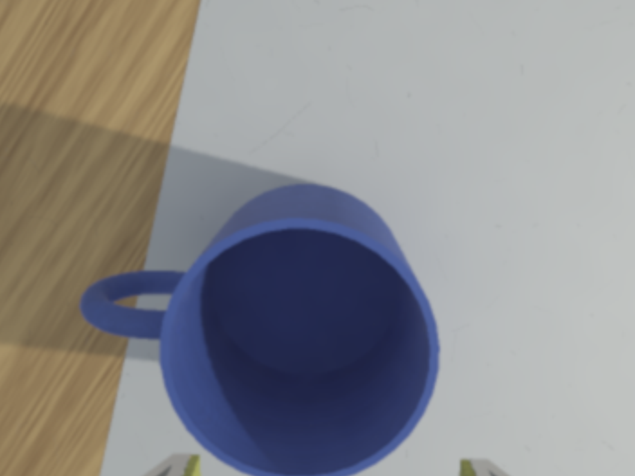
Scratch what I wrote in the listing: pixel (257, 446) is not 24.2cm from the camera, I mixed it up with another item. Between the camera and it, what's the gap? The camera is 24.4cm from pixel (257, 446).
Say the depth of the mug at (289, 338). 31.3cm, roughly.
